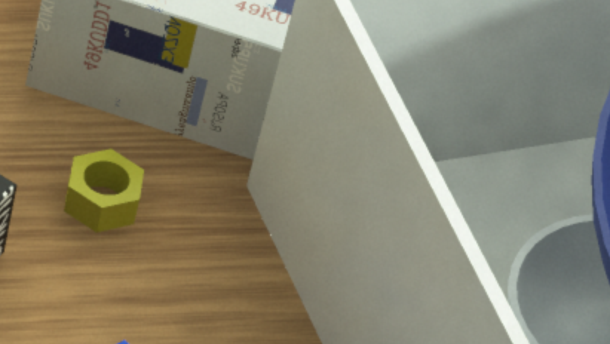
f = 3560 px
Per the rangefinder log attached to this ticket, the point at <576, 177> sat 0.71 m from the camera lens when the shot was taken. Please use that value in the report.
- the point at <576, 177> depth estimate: 0.71 m
